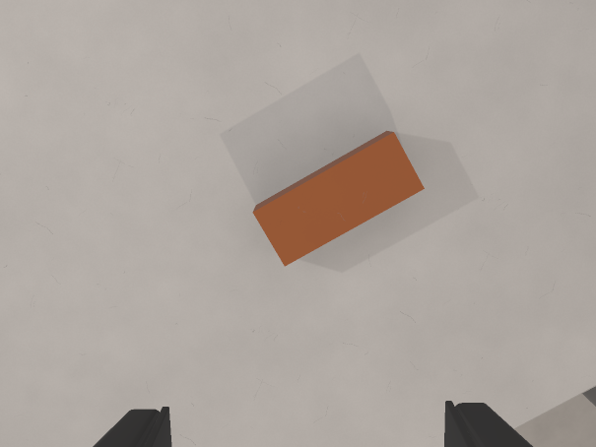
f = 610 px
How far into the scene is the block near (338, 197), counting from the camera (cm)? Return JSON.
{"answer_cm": 31.7}

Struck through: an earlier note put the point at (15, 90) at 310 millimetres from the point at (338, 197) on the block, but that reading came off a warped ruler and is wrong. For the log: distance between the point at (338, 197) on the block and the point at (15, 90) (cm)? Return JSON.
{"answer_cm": 18.7}

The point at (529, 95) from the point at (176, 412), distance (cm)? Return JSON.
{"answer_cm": 27.4}

